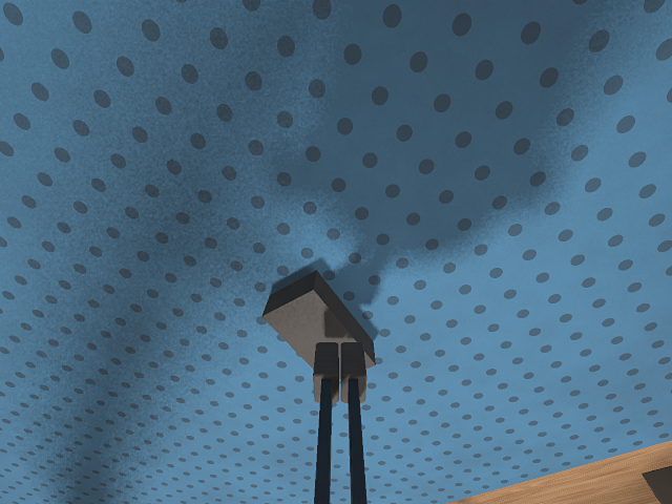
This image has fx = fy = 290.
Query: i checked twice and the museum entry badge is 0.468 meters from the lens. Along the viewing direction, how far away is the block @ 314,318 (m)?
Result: Somewhere near 0.125 meters.
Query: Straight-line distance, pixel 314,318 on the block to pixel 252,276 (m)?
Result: 0.035 meters or so.
